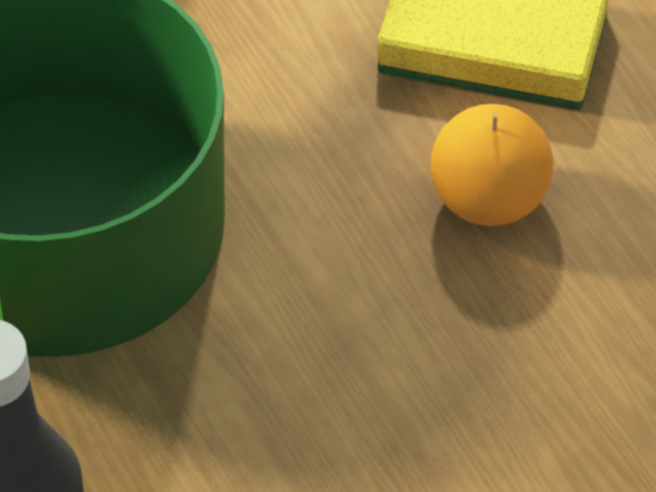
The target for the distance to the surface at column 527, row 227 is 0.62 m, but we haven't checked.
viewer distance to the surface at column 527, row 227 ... 1.46 m
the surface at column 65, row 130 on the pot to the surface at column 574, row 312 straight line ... 0.28 m
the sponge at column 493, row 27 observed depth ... 1.51 m
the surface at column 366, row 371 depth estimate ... 1.41 m
